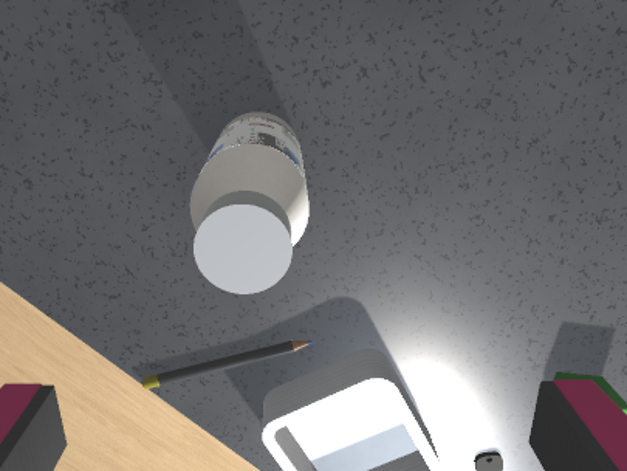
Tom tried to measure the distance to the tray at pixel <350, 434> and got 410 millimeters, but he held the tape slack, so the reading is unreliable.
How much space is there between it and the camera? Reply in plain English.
I'd say 337 millimeters.
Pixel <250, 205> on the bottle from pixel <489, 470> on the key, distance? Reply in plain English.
Roughly 298 millimeters.
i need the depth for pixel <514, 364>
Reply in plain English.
Estimated at 326 millimeters.
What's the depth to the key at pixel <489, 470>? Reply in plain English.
355 millimeters.
